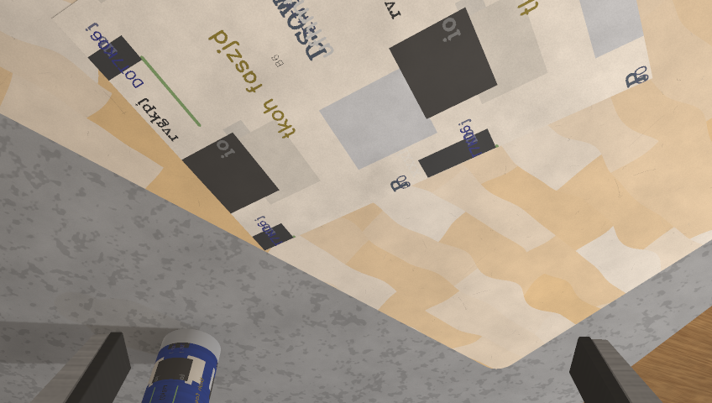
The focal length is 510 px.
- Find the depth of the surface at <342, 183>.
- about 36.6cm
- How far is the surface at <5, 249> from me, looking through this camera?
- about 40.1cm
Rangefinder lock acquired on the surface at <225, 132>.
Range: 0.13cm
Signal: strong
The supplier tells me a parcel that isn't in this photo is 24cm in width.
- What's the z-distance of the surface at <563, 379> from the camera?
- about 52.2cm
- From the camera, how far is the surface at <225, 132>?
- It looks closer to 33.9cm, so I'd double-check that 0.13cm.
